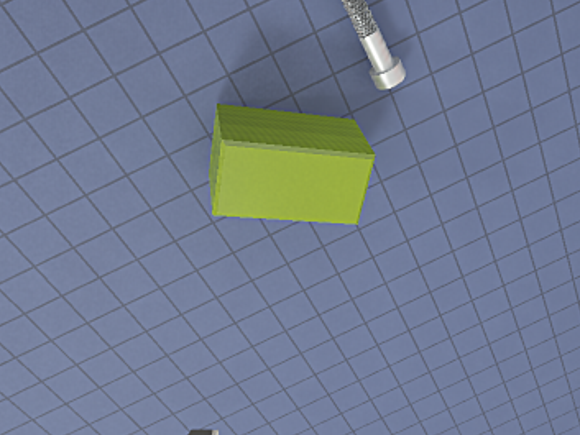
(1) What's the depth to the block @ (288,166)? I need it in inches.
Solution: approx. 8.5 in
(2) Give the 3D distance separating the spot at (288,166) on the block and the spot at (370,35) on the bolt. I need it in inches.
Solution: approx. 2.2 in
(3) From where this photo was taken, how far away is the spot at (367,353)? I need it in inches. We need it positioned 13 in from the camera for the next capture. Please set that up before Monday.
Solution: approx. 12.5 in
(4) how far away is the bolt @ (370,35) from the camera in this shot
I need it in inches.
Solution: approx. 8.7 in
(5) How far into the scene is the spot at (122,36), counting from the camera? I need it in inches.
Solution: approx. 8.6 in
